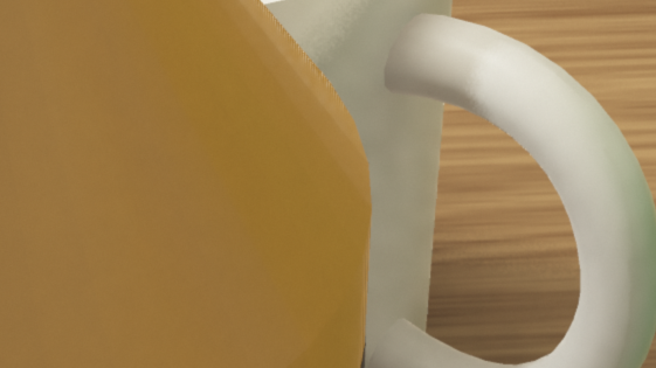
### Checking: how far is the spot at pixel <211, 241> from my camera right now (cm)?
16.4 cm

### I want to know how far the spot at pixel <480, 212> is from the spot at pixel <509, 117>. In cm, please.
10.2 cm

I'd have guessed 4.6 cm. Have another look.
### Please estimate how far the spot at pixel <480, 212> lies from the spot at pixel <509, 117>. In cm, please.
10.2 cm

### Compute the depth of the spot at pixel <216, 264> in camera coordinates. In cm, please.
16.4 cm

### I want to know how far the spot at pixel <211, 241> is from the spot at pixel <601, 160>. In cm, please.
9.6 cm

